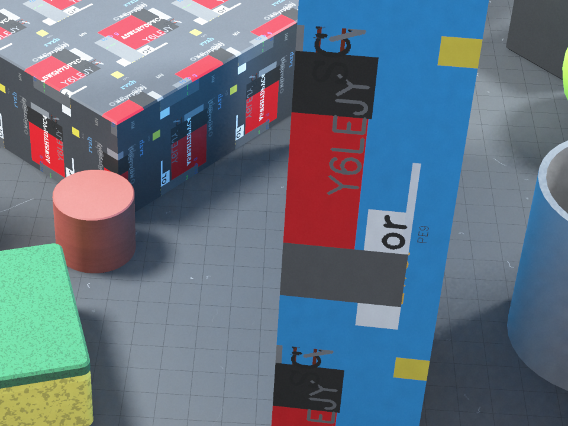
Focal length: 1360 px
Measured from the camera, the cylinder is 22.5 in away.
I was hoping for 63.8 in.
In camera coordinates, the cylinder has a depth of 22.5 in.
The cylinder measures 1.3 in across.
